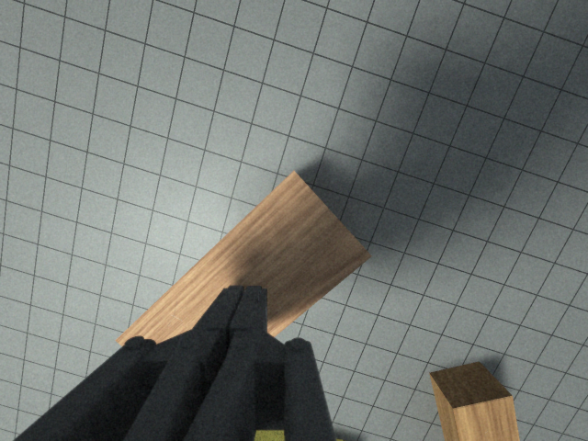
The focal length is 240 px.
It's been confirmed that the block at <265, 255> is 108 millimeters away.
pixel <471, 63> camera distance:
124 millimeters
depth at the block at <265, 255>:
108 millimeters
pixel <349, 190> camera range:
137 millimeters
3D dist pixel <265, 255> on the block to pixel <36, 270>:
159 millimeters
